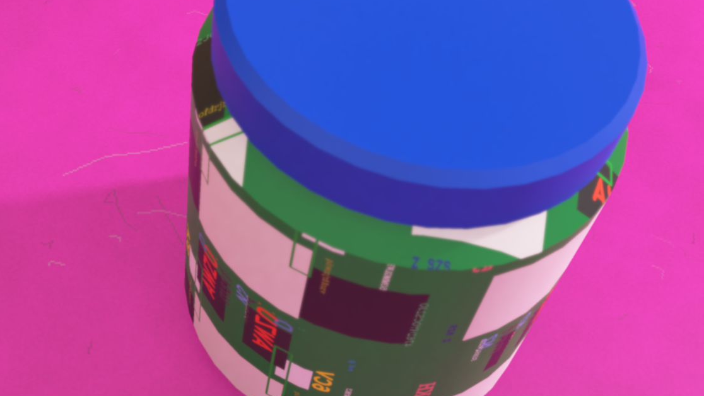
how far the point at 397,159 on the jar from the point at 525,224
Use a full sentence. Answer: The direct distance between the point at 397,159 on the jar and the point at 525,224 works out to 0.029 metres.
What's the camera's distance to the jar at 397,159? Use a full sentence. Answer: The camera is separated from the jar at 397,159 by 0.151 metres.
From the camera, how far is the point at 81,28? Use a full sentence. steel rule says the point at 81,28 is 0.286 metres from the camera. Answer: The z-distance from the camera to the point at 81,28 is 0.286 metres.
